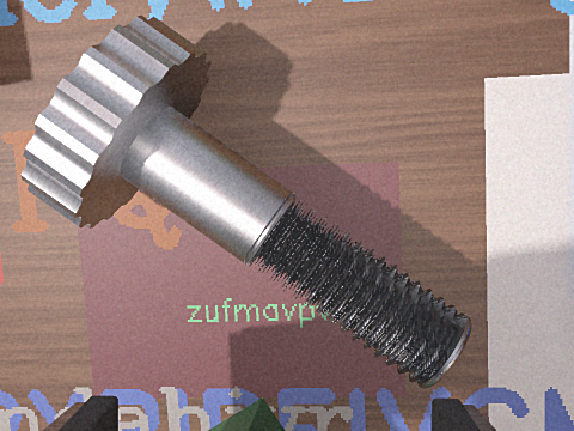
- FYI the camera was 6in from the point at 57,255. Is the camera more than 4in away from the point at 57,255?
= Yes
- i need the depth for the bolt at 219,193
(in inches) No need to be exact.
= 5
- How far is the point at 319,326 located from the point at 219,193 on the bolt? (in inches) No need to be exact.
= 2
